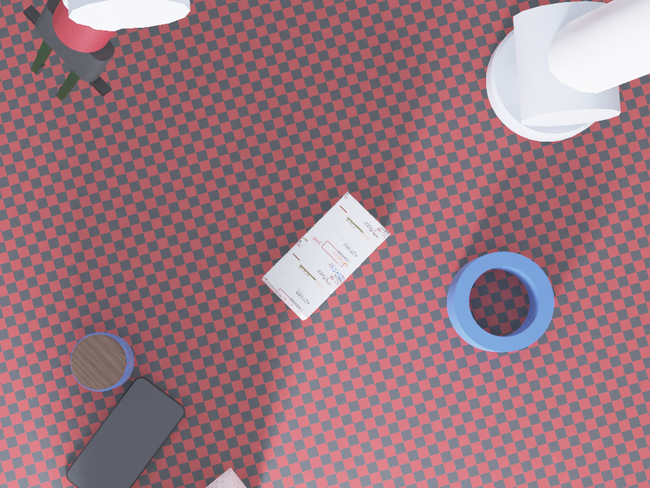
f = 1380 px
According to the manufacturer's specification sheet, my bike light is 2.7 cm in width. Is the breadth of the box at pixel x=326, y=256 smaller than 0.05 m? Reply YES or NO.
NO.
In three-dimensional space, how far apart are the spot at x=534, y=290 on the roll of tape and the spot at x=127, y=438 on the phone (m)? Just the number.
0.47
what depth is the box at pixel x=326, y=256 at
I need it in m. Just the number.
1.46
